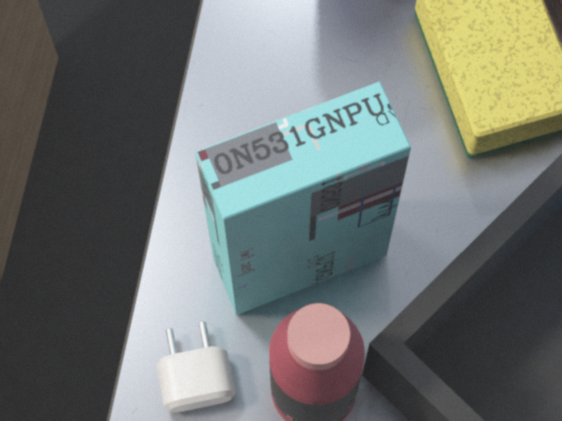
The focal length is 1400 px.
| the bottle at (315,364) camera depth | 0.666 m |
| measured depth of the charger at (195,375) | 0.77 m |
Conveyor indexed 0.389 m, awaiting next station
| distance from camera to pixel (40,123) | 1.758 m |
